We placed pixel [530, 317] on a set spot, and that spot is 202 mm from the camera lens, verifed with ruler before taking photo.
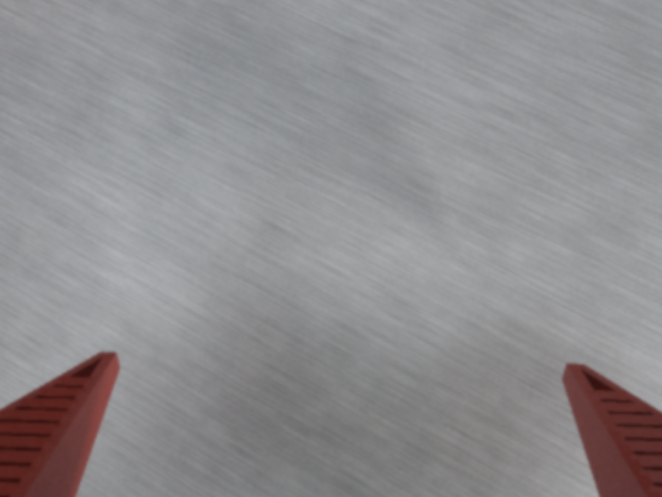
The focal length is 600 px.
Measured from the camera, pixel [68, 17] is 227 mm away.
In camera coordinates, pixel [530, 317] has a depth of 202 mm.
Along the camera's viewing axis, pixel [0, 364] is 219 mm out.
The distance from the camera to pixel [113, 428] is 213 mm.
